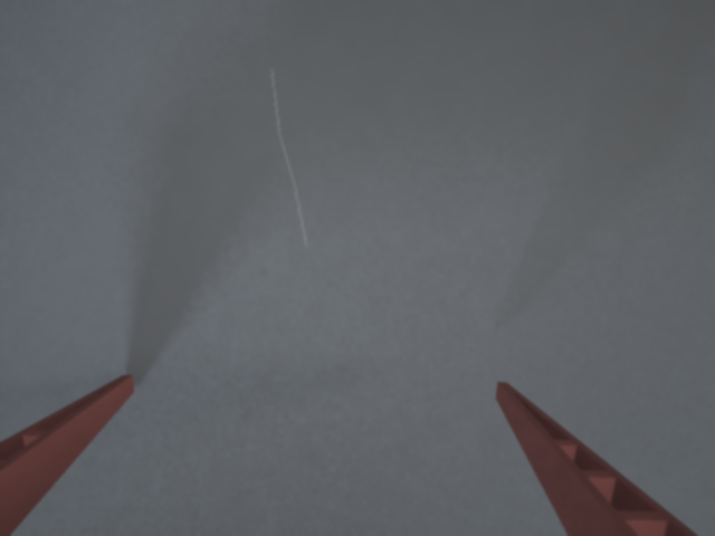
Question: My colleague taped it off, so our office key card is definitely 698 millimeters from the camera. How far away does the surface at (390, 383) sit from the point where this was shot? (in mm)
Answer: 132 millimeters.

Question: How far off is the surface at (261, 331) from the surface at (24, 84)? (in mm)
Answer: Approximately 84 millimeters.

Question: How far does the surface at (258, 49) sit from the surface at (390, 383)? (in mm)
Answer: Around 105 millimeters, point to point.

